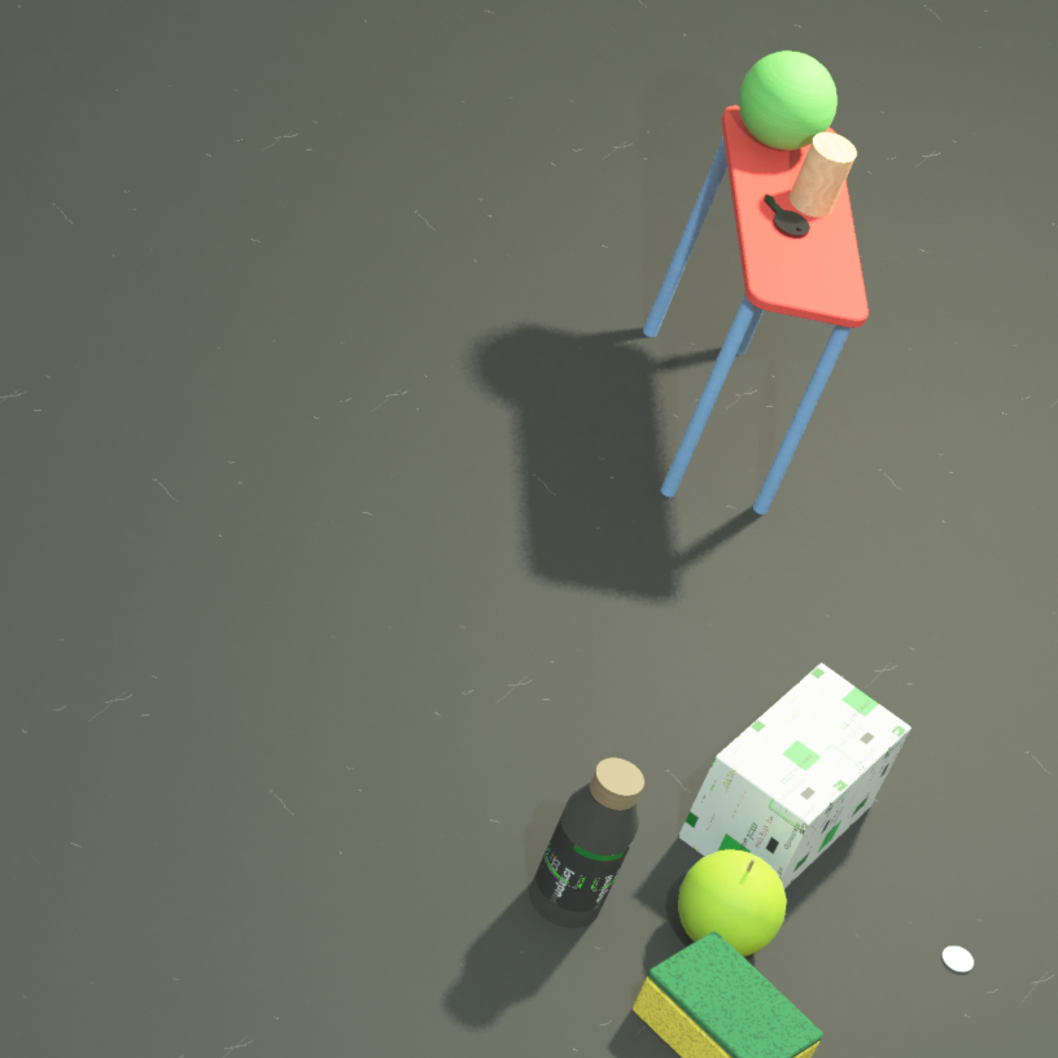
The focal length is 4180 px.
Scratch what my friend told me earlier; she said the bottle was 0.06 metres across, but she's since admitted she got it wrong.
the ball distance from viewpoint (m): 2.81
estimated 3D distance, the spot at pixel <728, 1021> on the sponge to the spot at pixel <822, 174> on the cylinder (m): 0.62
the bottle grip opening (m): 0.04
